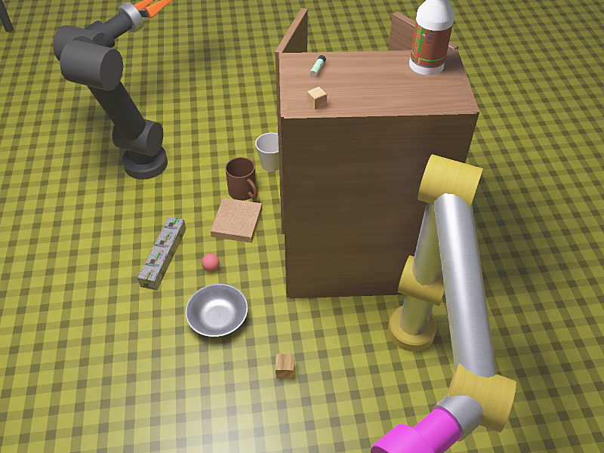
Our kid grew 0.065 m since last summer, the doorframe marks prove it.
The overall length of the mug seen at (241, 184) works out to 0.115 m.
